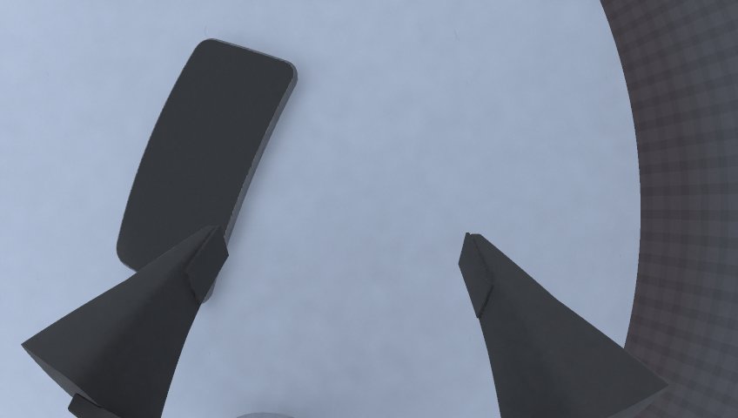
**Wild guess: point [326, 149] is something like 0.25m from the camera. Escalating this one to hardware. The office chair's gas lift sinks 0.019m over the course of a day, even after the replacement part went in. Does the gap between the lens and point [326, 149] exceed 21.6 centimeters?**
no

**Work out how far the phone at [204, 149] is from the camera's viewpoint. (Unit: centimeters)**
around 14.5 centimeters

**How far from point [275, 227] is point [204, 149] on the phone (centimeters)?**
around 6.1 centimeters

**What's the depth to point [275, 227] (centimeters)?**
around 16 centimeters

